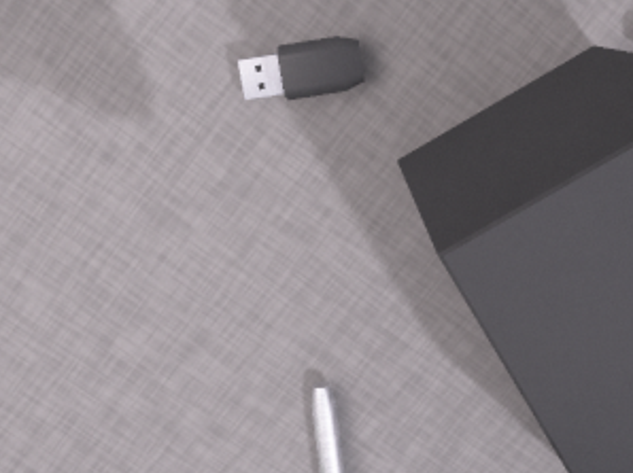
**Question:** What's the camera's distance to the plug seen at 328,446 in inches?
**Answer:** Roughly 10.5 inches.

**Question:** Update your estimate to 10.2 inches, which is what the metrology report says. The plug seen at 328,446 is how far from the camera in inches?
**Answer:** 10.2 inches.

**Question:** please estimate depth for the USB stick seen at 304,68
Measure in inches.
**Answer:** Roughly 8.8 inches.

